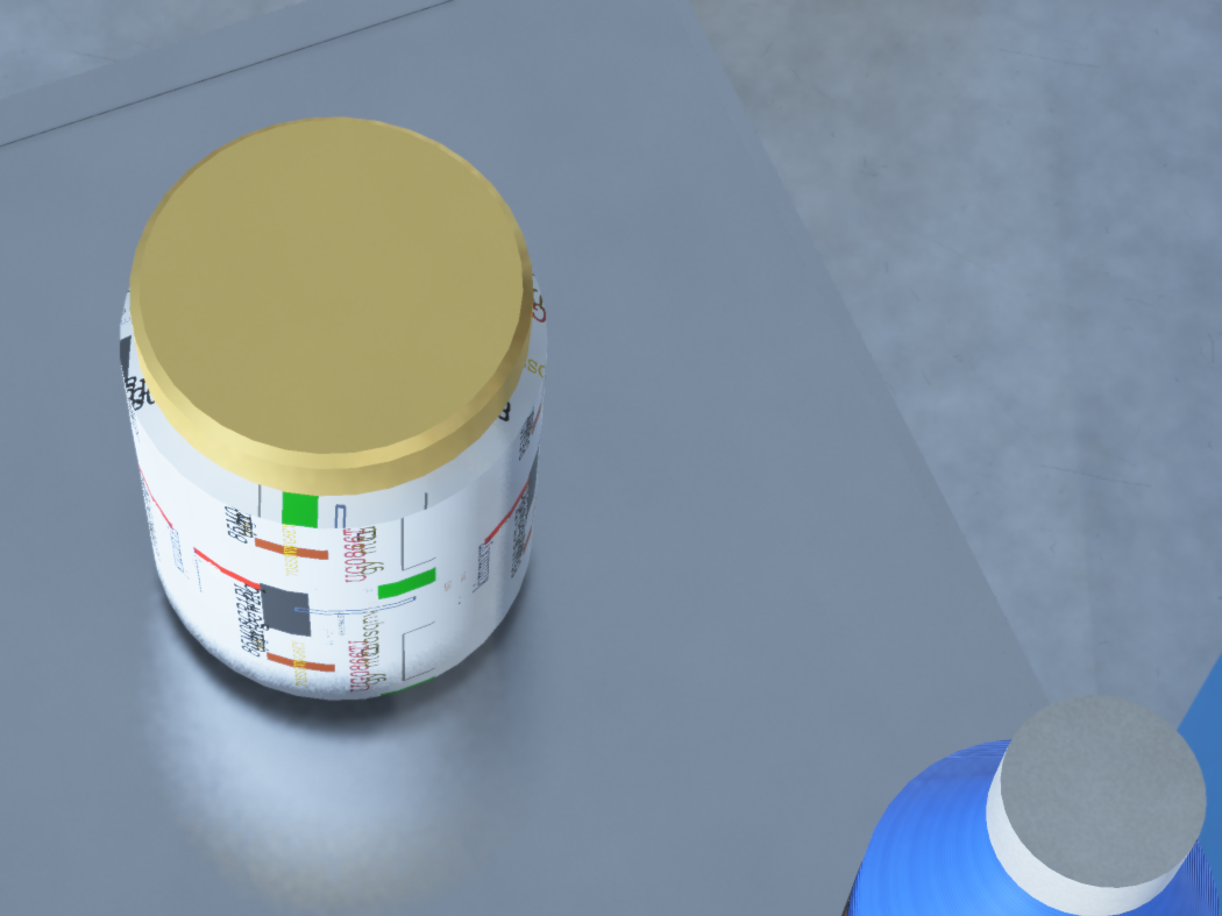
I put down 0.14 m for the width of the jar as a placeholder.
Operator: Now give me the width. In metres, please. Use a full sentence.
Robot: The jar measures 0.077 m across.
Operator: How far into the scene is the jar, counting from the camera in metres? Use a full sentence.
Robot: The z-distance from the camera to the jar is 0.567 m.
